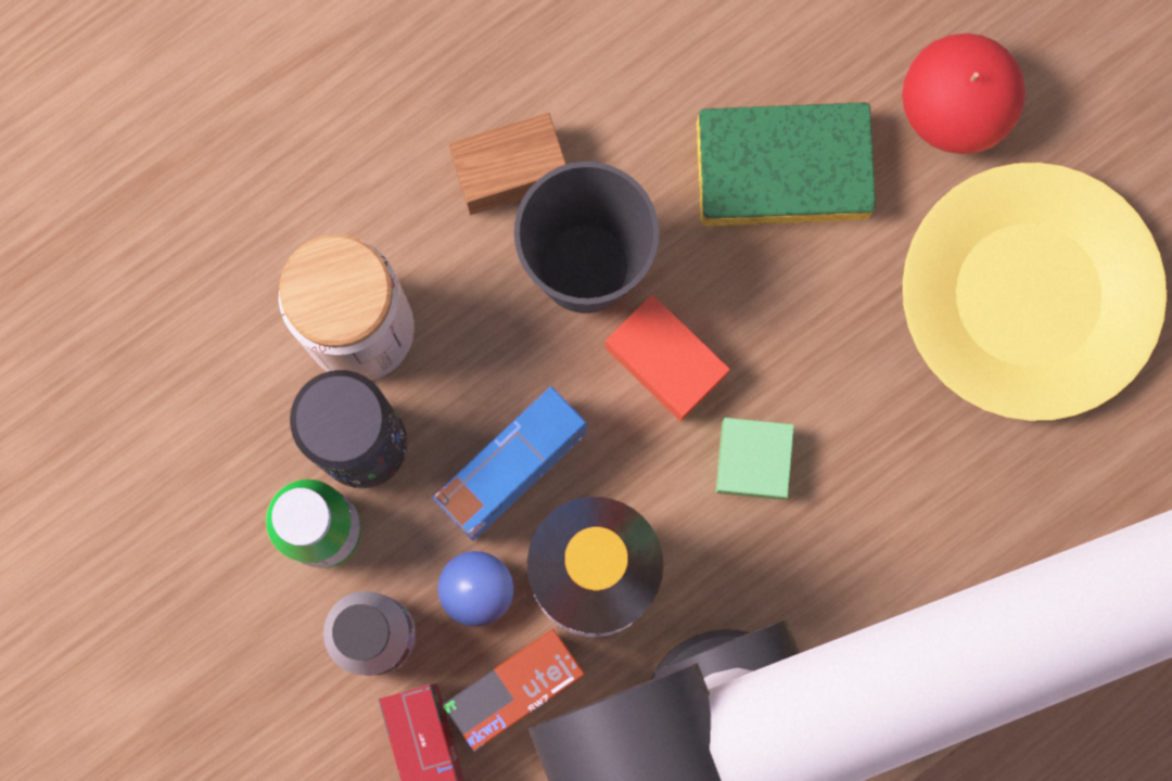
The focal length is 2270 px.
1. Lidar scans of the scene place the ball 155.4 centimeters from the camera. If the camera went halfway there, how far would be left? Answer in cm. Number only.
77.7
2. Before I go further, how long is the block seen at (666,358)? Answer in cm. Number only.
7.5
